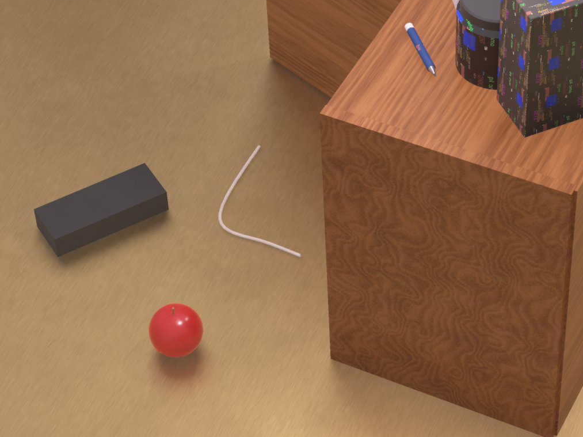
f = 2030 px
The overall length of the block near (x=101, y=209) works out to 0.16 meters.
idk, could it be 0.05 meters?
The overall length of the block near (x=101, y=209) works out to 0.16 meters.
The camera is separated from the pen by 2.19 meters.
